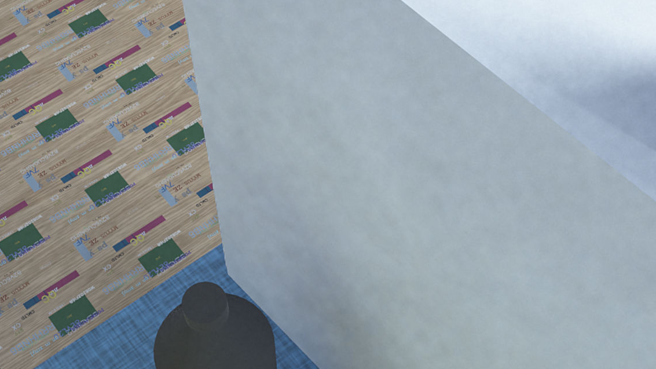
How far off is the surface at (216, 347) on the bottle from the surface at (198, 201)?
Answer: 49.4 inches
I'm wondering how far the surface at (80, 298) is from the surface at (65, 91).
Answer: 18.6 inches
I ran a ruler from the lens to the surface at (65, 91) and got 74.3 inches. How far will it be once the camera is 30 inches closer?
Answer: 44.3 inches
